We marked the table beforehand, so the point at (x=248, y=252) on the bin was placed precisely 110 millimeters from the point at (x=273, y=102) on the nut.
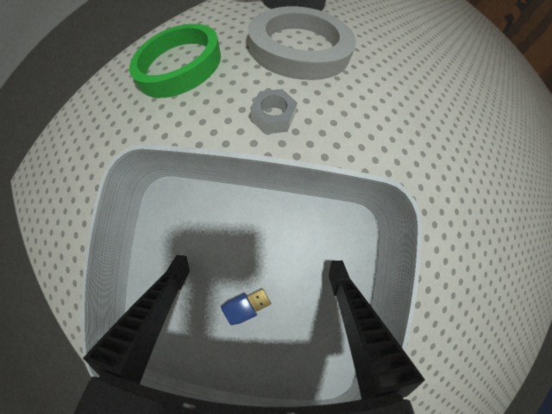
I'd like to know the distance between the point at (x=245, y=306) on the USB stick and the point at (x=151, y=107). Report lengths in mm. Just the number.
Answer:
175
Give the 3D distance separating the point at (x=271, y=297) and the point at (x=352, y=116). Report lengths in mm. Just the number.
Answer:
149
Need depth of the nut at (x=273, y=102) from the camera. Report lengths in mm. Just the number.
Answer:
158
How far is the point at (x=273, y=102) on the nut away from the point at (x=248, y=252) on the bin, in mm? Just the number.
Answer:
110
